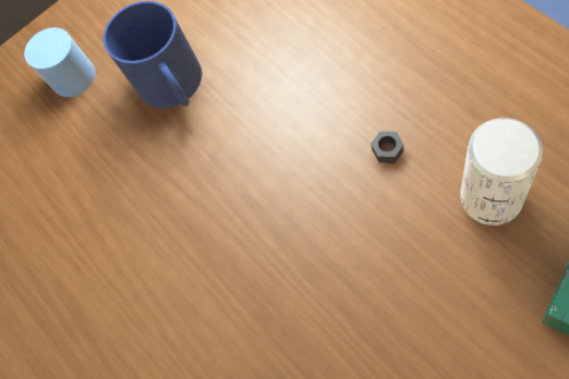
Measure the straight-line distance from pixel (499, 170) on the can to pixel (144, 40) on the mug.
About 48 cm
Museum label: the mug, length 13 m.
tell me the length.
That 13 m doesn't fit this picture. I'd estimate 13 cm.
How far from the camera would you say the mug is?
About 81 cm
